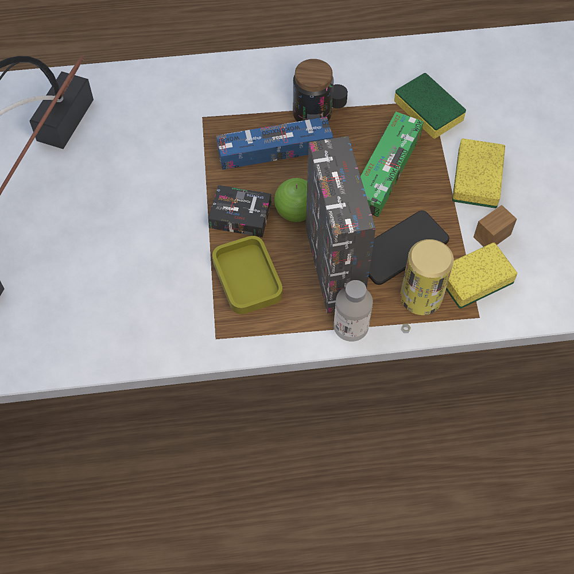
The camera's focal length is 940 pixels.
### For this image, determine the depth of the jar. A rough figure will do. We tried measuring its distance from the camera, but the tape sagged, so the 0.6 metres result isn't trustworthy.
about 1.6 metres

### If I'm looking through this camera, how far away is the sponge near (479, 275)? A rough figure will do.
about 1.5 metres

